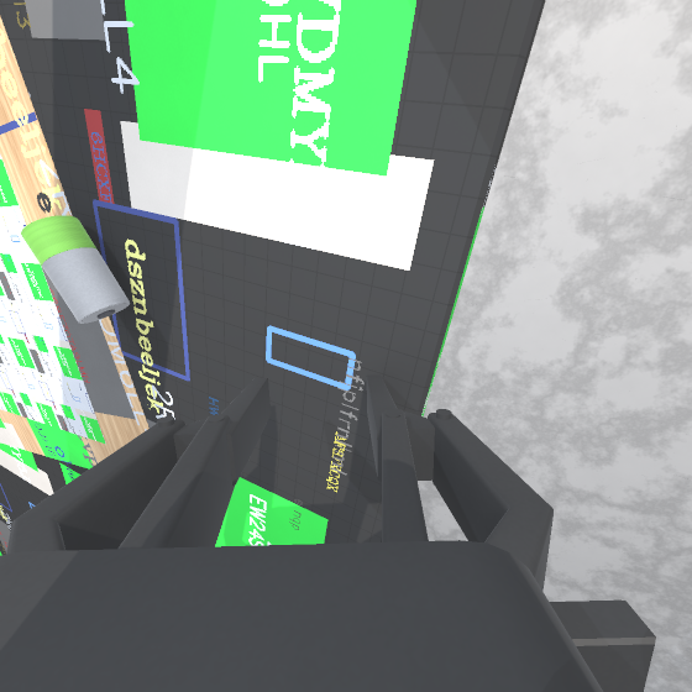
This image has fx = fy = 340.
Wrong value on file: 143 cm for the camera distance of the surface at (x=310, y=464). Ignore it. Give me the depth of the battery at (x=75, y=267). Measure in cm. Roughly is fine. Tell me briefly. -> About 17 cm.
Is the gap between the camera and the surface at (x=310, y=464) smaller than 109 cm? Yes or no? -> yes
